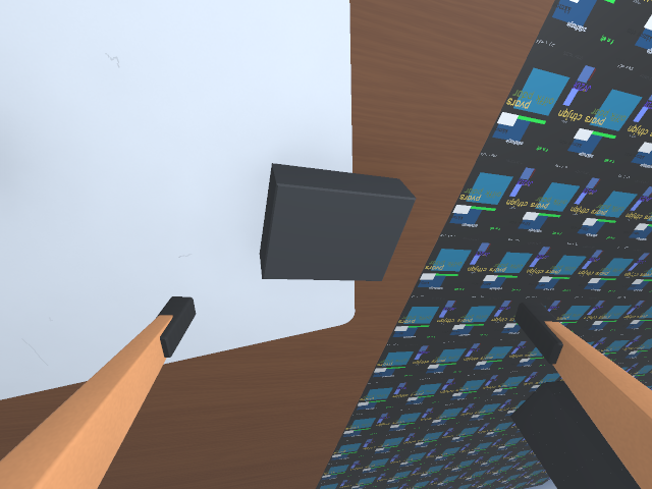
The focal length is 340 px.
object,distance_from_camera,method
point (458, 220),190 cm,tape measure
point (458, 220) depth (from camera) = 190 cm.
